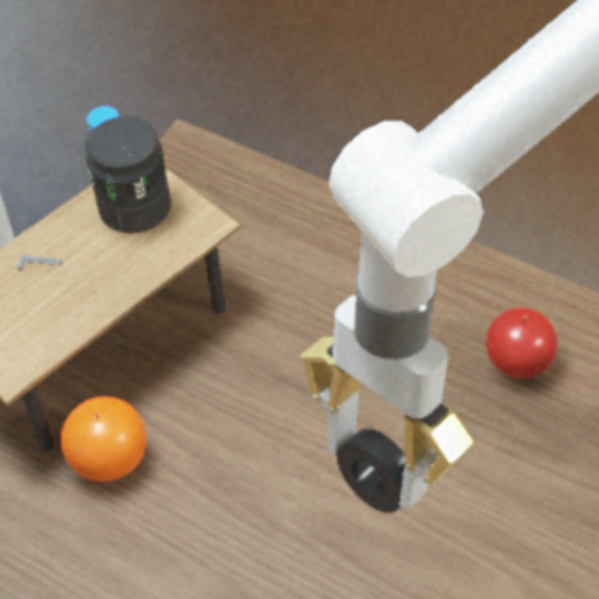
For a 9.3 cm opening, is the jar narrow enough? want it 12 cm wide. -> Yes
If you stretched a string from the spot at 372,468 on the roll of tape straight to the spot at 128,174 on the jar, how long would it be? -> 39.5 cm
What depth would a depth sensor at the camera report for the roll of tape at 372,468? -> 97.5 cm
